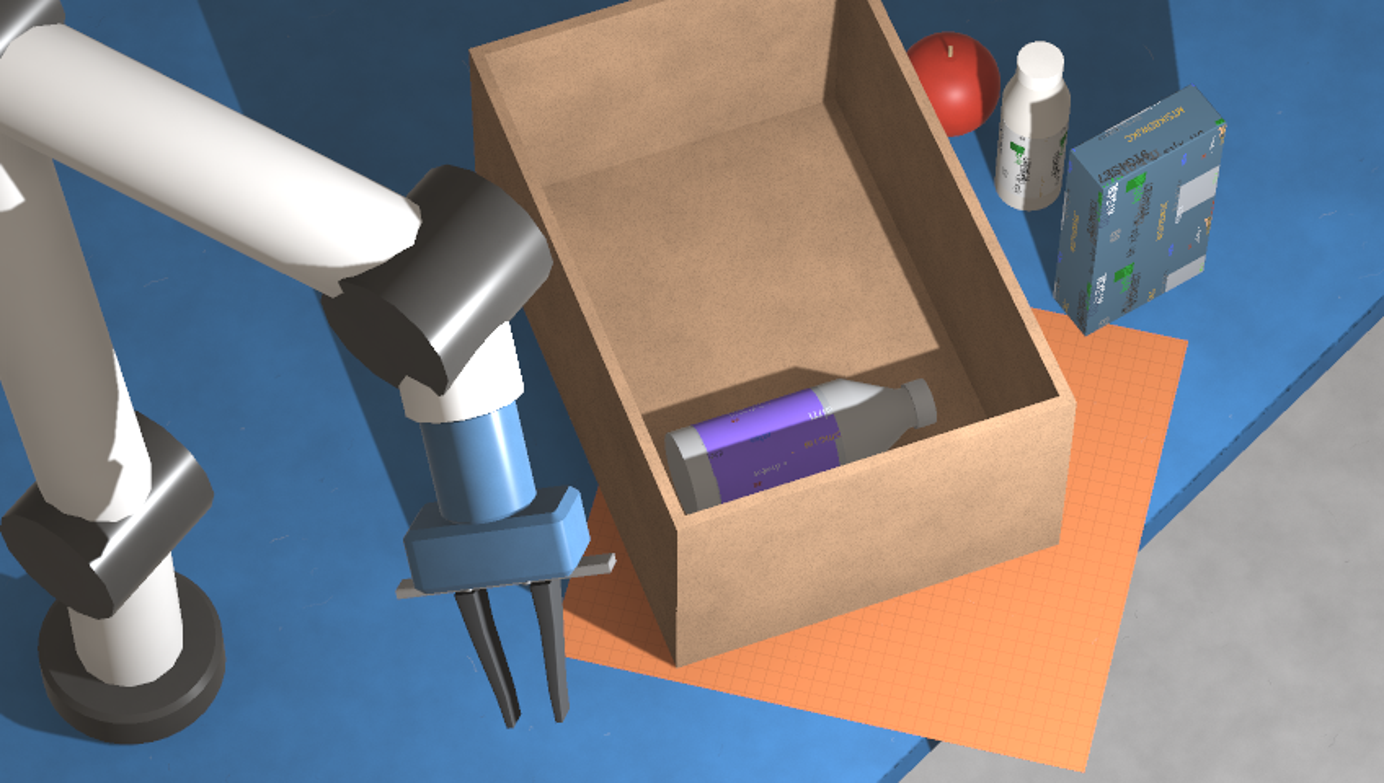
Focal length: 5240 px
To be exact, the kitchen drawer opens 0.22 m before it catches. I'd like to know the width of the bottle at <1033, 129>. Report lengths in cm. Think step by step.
Depth ≈ 340.8 cm
Edge pixels: (1001, 122), (1066, 129)
Size in pixels = √((1066 - 1001)² + (129 - 122)²) = 65 px
Real size = depth × size in pixels / focal length = 340.8 × 65 / 5240 = 4.2 cm
